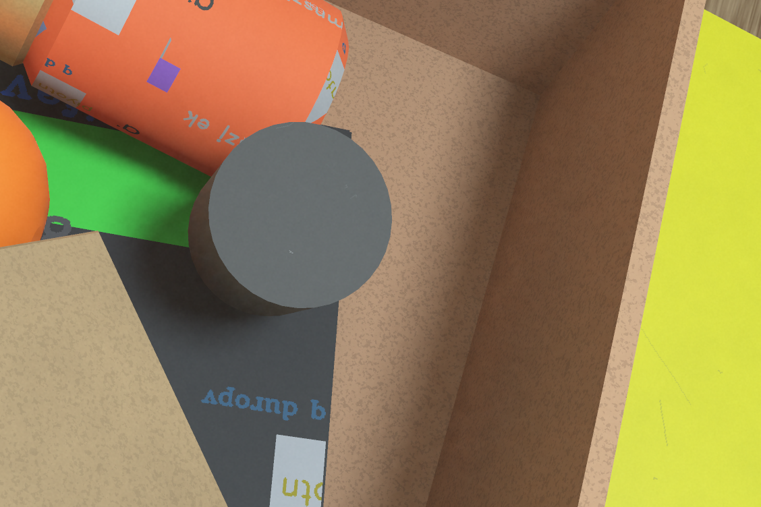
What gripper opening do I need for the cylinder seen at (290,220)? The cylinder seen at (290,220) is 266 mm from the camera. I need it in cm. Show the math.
Depth = 26.6 cm (as stated)
Endpoints: (219, 167), (365, 281)
Span in the image = √((365 − 219)² + (281 − 167)²) = 185 px
Focal length ≈ 1070 px
Physical span = depth × span in the image ÷ focal length = 26.6 × 185 ÷ 1070 = 4.6 cm
